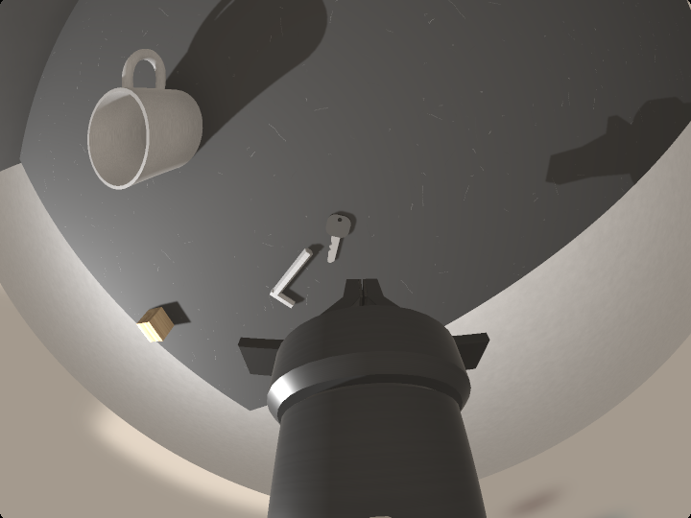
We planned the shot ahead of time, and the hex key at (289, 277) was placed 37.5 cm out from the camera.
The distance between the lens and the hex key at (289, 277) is 37.5 cm.
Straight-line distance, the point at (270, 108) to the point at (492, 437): 397.6 cm.
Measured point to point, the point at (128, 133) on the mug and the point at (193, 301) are 30.4 cm apart.
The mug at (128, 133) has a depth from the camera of 25.2 cm.
